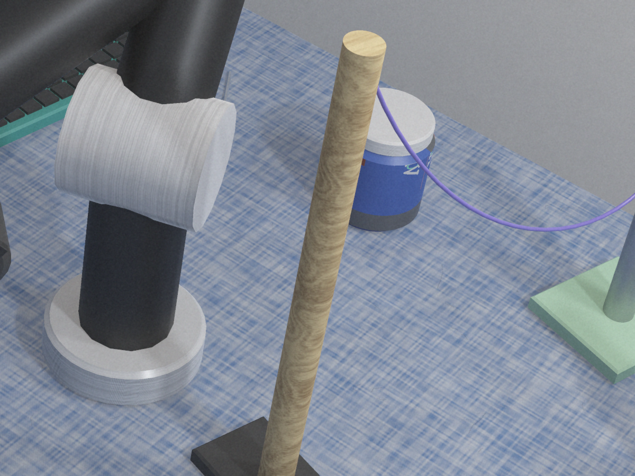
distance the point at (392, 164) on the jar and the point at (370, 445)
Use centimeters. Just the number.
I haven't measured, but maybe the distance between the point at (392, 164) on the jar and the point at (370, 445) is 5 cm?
25
